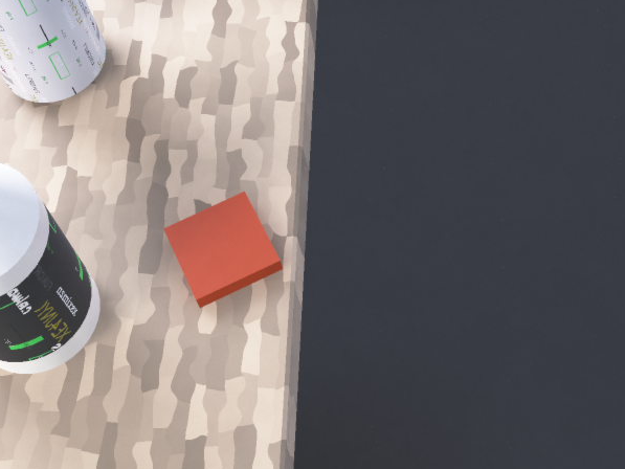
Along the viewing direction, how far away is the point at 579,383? About 54.7 in.
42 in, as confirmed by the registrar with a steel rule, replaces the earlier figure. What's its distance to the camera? No need to estimate: it's 42 in.
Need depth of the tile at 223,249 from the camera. Depth: 18.2 in.
